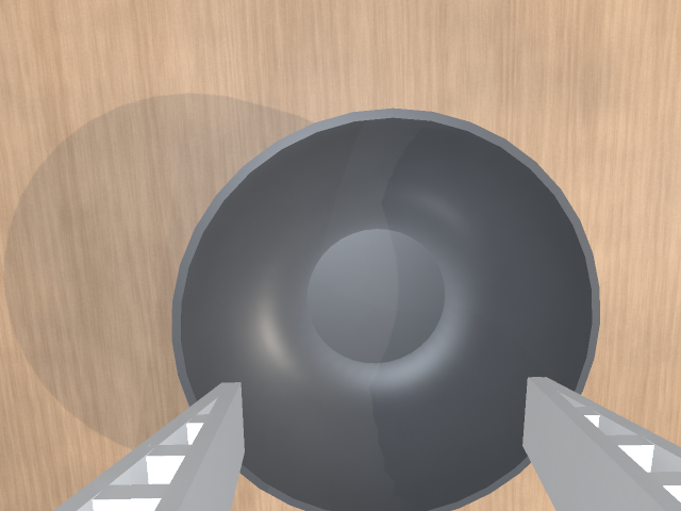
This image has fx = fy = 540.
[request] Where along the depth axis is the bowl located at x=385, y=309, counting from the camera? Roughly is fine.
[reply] ~23 centimeters.
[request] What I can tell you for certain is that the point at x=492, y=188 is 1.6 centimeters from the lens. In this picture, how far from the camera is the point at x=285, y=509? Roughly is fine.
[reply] ~25 centimeters.
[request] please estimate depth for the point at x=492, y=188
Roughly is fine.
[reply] I think there's been a mix-up: it looks like 20 centimeters, not 1.6 centimeters.
